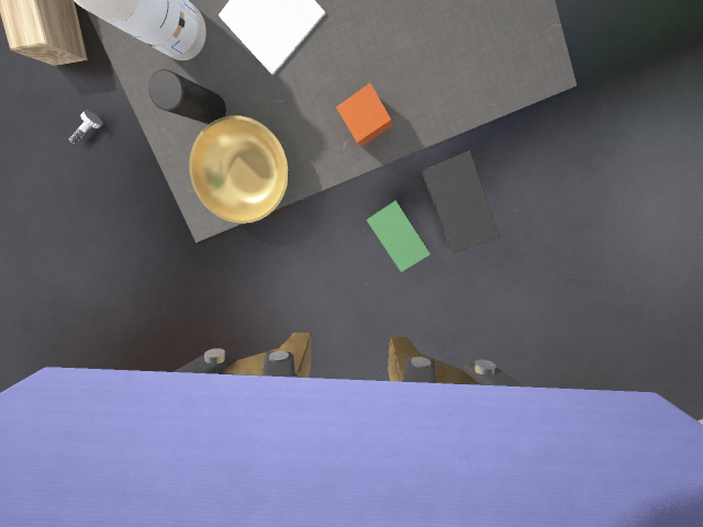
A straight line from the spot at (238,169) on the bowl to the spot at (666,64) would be 0.414 m long.
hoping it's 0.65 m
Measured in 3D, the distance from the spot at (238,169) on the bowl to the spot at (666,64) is 0.414 m.
